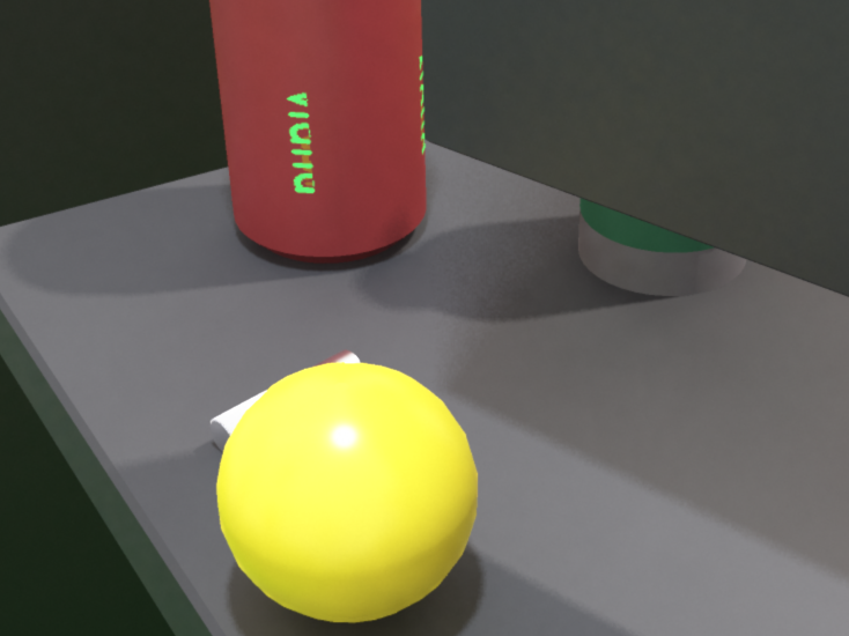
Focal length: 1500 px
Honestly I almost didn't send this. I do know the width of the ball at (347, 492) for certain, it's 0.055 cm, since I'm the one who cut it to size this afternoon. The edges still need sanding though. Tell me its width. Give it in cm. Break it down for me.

0.055 cm can't be right, so I'll go by the picture.
Distance ≈ 31.7 cm
Edges: (218, 492), (477, 492)
Span in pixels = 477 - 218 = 259 px
Real span = distance · span in pixels / focal length = 31.7 · 259 / 1500 = 5.5 cm
